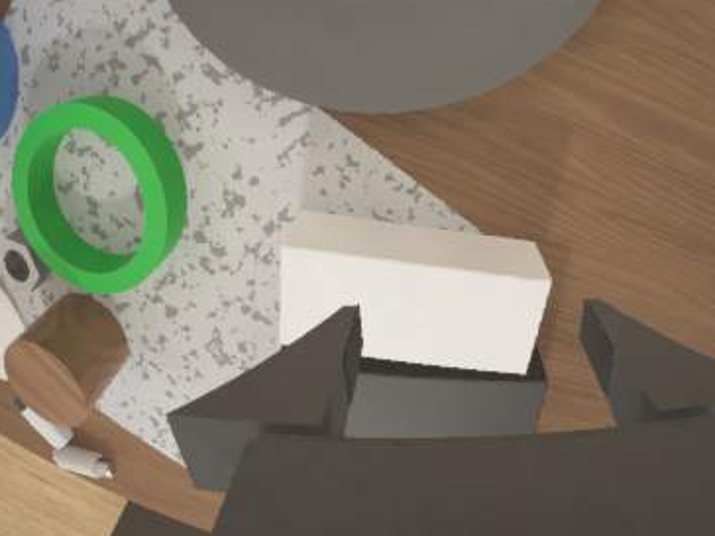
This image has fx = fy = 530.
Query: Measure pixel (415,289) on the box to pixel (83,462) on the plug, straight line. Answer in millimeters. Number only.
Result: 299
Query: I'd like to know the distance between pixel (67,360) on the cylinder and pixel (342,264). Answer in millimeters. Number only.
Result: 162
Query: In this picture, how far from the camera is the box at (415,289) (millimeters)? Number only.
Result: 216
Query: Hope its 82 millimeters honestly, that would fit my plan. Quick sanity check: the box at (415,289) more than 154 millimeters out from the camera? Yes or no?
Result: Yes
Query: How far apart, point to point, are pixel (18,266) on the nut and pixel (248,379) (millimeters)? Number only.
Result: 257
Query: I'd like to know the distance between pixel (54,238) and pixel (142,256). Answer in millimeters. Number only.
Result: 63
